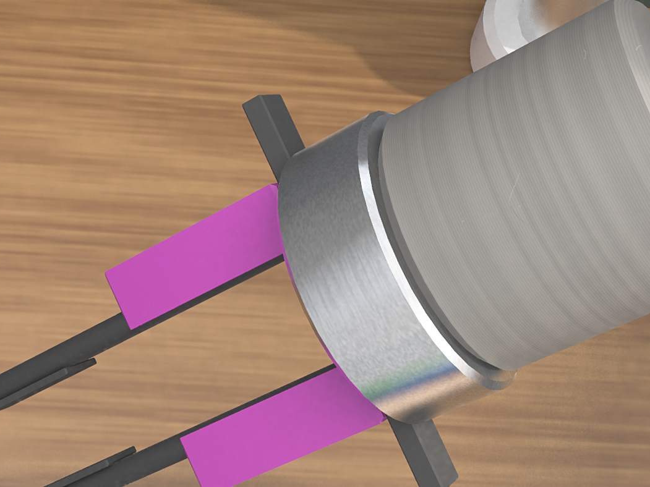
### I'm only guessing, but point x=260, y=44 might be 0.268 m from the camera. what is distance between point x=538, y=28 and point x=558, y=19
0.015 m

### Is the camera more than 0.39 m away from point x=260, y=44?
yes

